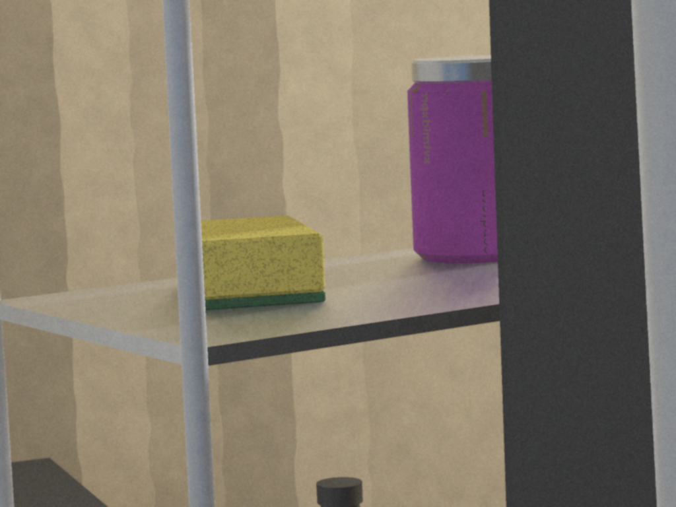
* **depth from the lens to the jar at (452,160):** 1374 mm
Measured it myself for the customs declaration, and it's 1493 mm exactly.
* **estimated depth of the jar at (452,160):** 1493 mm
